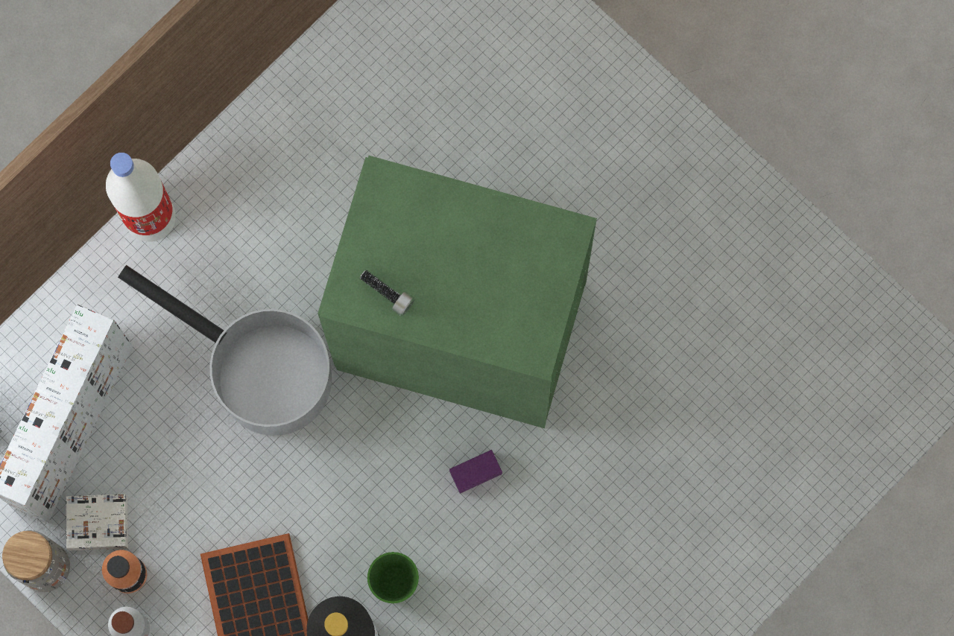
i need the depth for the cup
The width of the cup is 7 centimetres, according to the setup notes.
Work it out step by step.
Physical size ≈ 7.0 cm (your figure)
Endpoints: (367, 577), (418, 577)
Size in pixels = 418 − 367 = 51 px
Focal length ≈ 2580 px
Distance = focal length × physical size / size in pixels = 2580 × 7.0 / 51 = 354.1 cm
